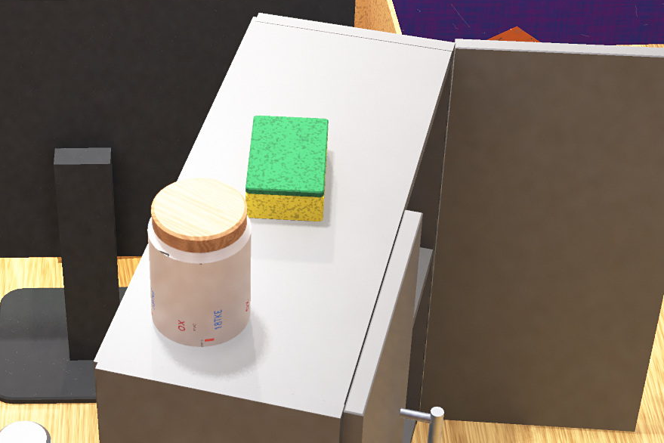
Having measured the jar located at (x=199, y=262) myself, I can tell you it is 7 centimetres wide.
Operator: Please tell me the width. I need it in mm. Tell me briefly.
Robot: 70 mm
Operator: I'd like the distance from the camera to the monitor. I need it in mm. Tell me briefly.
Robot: 1743 mm.
